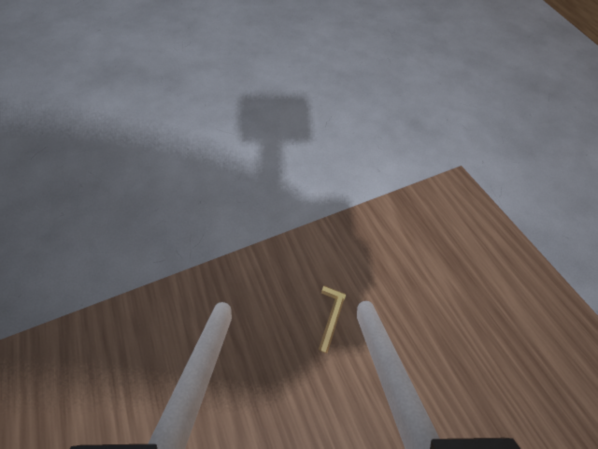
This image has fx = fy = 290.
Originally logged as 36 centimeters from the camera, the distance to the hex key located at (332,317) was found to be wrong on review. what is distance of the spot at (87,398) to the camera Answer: The camera is separated from the spot at (87,398) by 14.2 centimeters.
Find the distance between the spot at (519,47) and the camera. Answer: The spot at (519,47) is at a depth of 32.2 centimeters.
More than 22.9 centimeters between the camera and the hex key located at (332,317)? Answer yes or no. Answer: no
